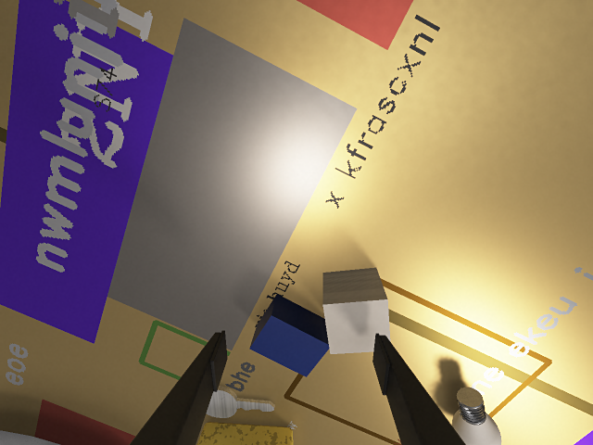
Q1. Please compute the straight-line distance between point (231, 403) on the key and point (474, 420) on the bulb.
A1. 15.4 centimeters

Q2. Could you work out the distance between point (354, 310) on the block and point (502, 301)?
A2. 9.1 centimeters

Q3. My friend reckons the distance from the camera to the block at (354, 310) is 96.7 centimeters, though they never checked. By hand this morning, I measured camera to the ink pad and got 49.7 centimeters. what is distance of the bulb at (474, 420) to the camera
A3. 16.8 centimeters

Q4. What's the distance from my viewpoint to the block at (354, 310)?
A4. 13.6 centimeters

